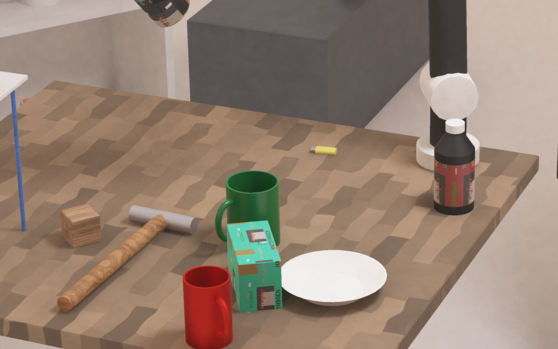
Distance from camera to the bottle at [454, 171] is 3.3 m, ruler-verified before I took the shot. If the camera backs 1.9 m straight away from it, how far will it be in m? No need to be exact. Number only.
5.2
